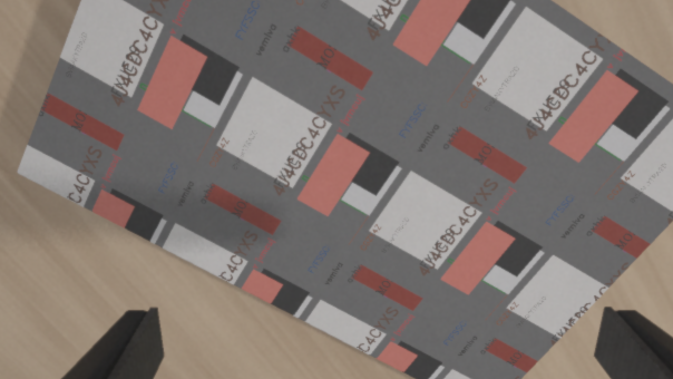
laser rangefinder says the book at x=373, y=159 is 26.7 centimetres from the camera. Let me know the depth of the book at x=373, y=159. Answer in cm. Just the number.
26.7
